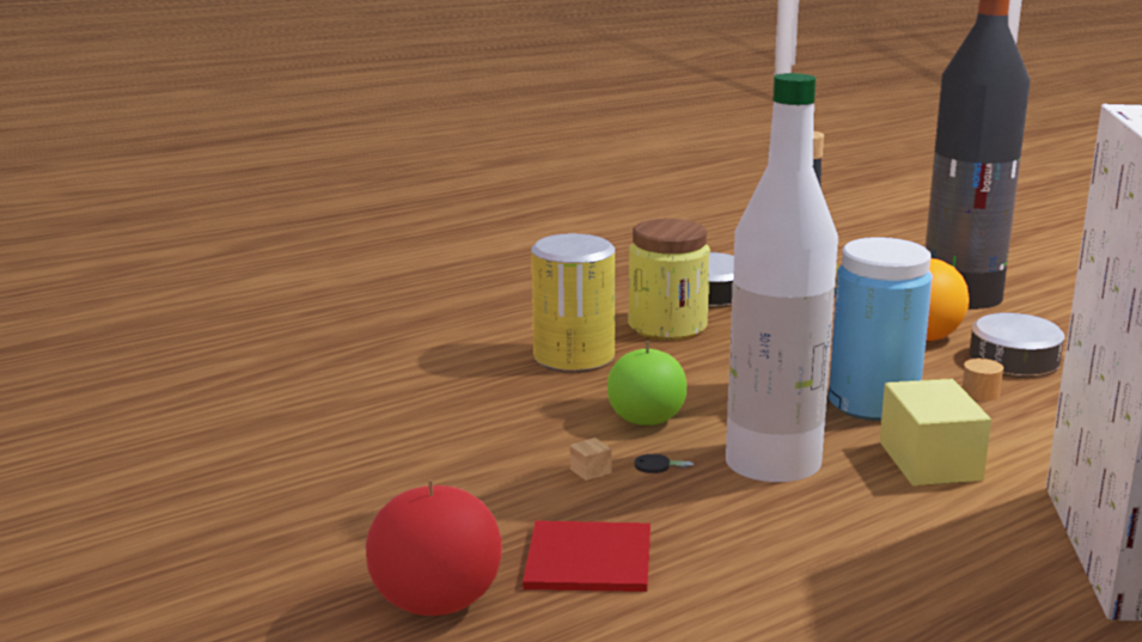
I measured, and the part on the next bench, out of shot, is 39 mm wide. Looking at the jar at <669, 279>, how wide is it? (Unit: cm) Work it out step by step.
Distance ≈ 128.6 cm
Endpoints: (629, 279), (708, 279)
Size in pixels = 708 − 629 = 79 px
Focal length ≈ 1350 px
Physical size = distance × size in pixels / focal length = 128.6 × 79 / 1350 = 7.5 cm
